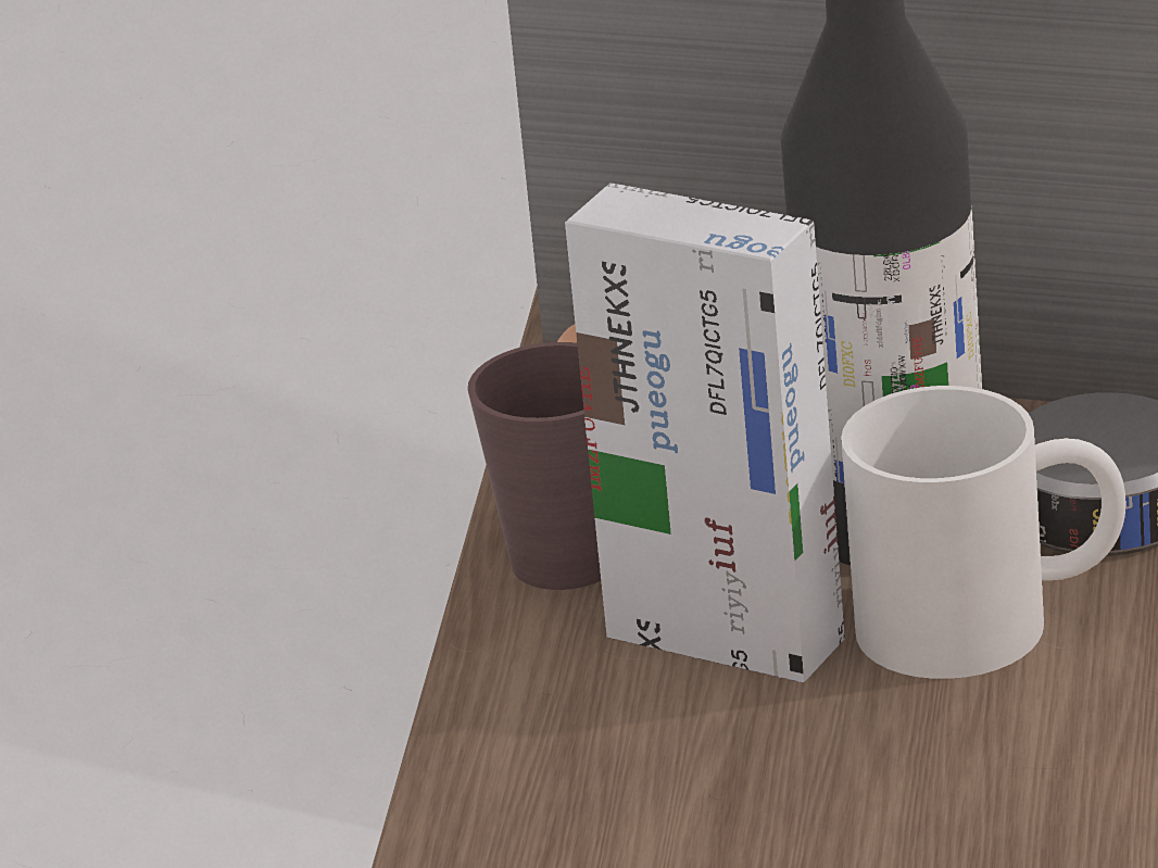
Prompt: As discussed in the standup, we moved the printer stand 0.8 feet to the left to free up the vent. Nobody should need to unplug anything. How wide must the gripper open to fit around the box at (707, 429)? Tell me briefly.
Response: About 0.3 feet.

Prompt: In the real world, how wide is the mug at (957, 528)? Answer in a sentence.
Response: That'd be about 0.4 feet.

